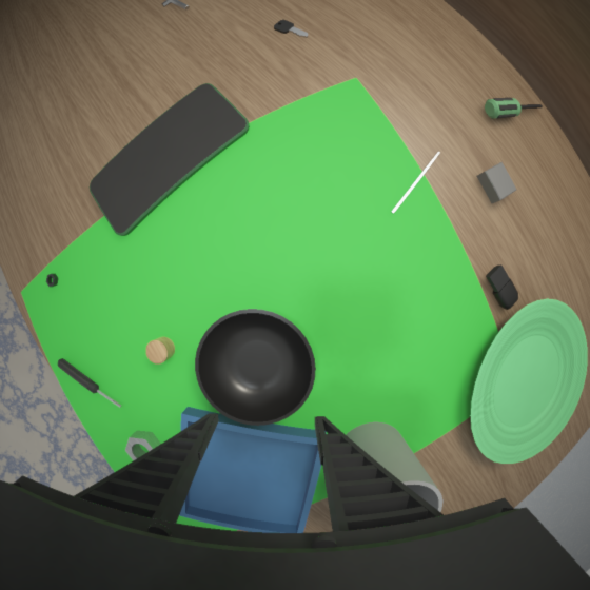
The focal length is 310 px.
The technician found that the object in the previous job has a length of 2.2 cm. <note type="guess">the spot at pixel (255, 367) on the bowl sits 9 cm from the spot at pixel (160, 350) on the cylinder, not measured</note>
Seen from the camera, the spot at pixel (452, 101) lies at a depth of 25 cm.
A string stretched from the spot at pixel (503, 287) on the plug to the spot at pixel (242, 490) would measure 32 cm.
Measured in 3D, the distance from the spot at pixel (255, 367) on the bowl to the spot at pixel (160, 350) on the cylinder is 8 cm.
